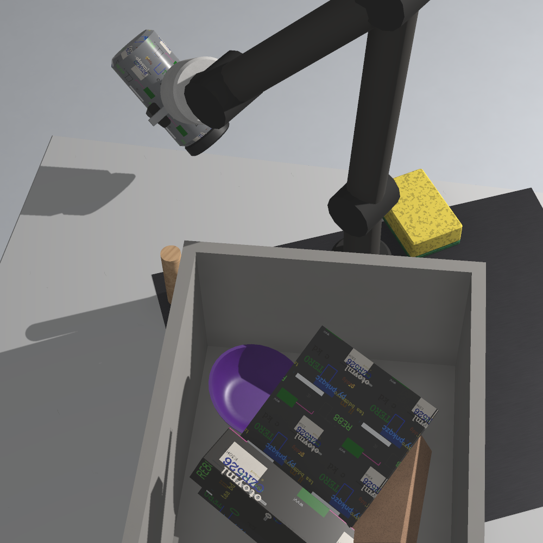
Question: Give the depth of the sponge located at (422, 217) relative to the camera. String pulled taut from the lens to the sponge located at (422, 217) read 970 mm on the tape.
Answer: The distance between the lens and the sponge located at (422, 217) is 970 mm.

